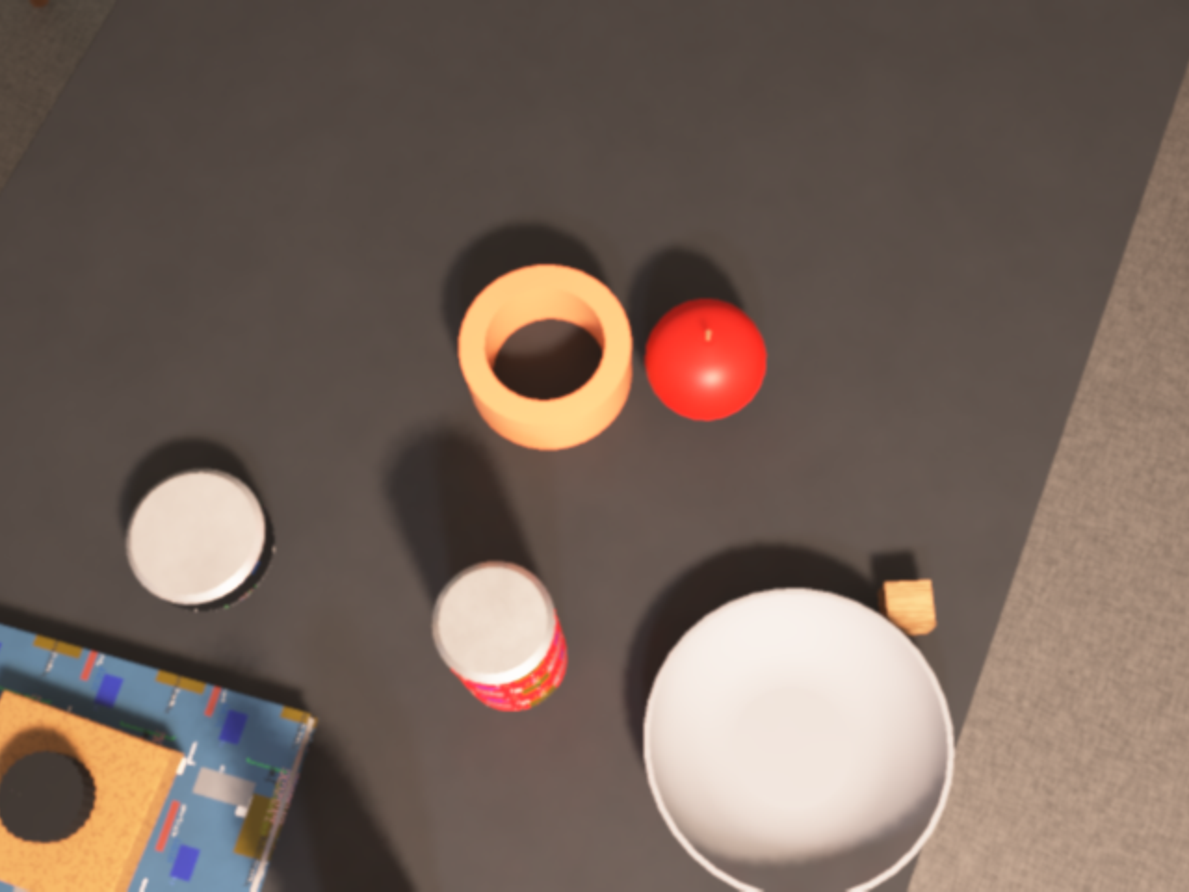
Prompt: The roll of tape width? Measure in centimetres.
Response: 10.7

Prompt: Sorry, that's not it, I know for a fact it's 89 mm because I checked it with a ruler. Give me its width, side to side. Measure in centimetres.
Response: 8.9

